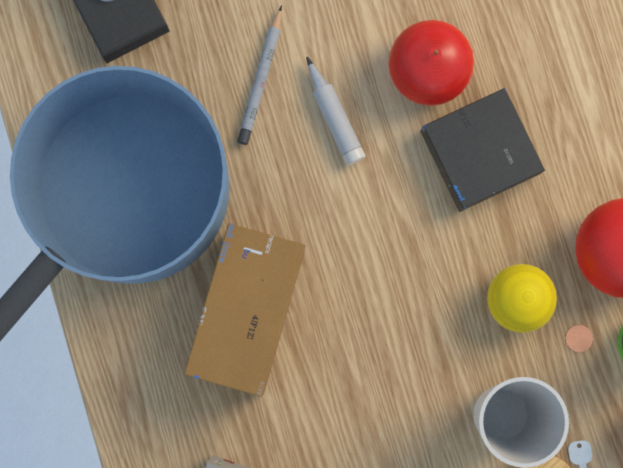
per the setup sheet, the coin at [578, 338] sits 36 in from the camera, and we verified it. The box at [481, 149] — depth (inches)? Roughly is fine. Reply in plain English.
That's 36 in.
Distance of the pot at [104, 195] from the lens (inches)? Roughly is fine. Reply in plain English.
The camera is 36 in from the pot at [104, 195].
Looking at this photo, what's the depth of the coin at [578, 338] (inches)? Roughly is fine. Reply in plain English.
That's 36 in.
